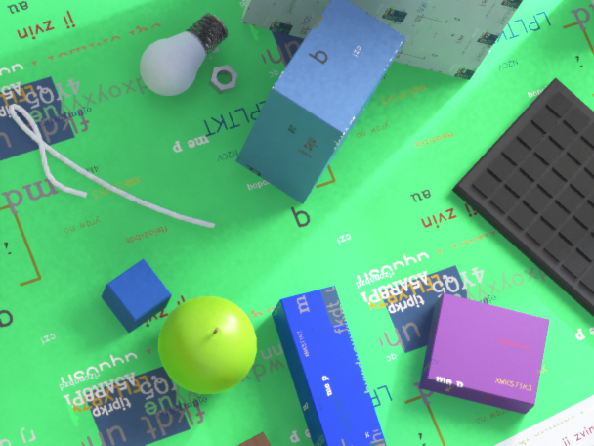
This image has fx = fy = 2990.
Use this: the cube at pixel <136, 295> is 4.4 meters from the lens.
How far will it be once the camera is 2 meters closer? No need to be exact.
2.4 meters

